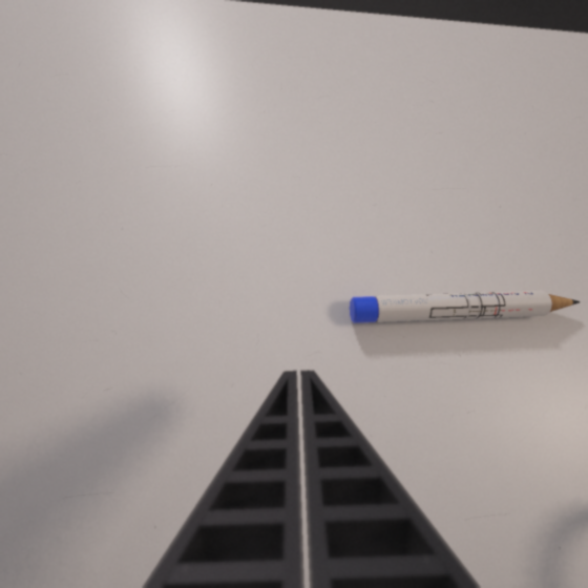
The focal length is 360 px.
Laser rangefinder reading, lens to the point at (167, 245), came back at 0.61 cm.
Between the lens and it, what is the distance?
I think there's been a mix-up: it looks like 20.8 cm, not 0.61 cm.
